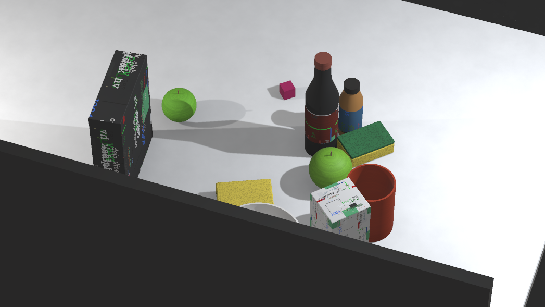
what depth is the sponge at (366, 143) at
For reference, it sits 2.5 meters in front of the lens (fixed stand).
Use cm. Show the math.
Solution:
Distance from the camera ≈ 250.0 cm, as given
So the depth is 250.0 cm.
